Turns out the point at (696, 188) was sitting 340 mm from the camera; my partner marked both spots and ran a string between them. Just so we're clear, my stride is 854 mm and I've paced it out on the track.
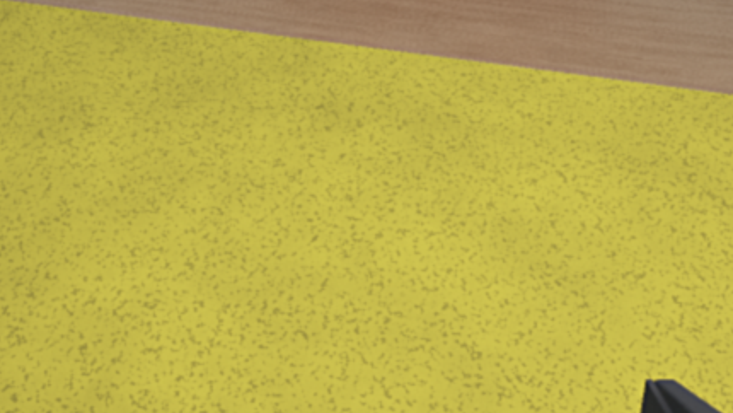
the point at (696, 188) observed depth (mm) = 340
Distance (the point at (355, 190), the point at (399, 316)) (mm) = 72
